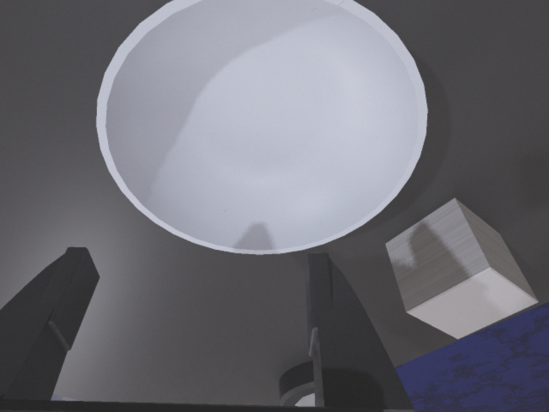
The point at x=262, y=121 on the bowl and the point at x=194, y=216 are 5.2 cm apart.
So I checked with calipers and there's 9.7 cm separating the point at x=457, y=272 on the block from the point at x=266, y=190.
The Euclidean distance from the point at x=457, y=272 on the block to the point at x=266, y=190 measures 9.7 cm.
